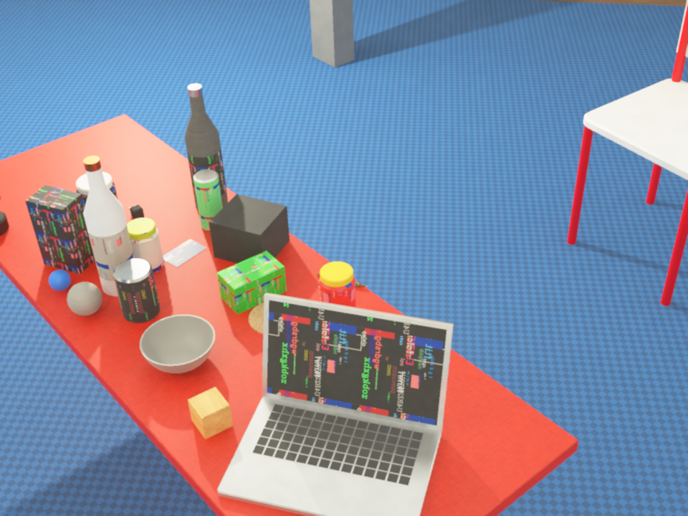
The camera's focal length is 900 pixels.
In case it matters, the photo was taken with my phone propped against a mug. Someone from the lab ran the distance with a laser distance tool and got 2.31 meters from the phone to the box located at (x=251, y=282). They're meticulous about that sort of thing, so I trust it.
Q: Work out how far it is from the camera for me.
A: 2.31 meters
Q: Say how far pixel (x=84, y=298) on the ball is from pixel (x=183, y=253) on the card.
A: 0.35 meters
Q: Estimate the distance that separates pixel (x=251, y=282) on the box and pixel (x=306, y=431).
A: 0.48 meters
